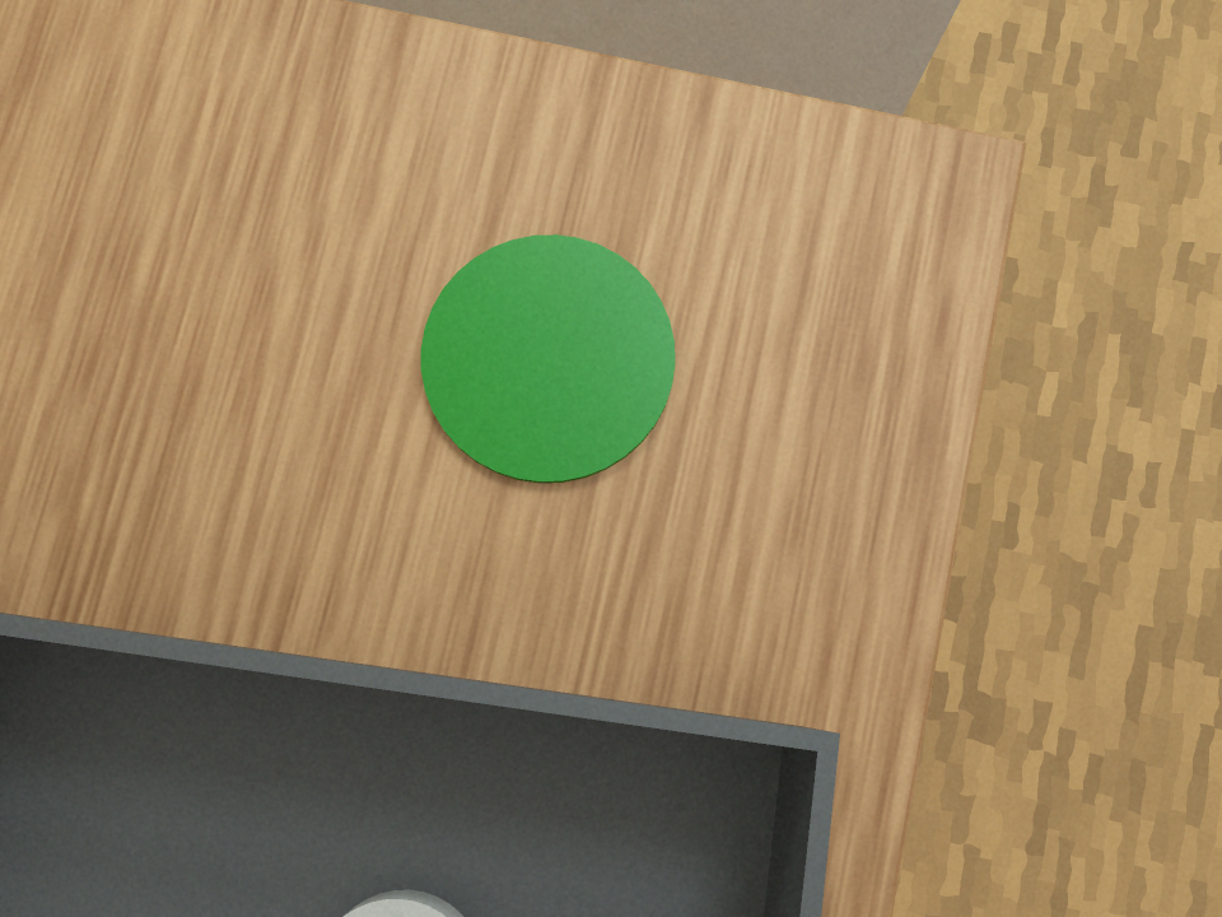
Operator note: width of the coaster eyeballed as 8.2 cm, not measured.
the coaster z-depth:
45.5 cm
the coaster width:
9.2 cm
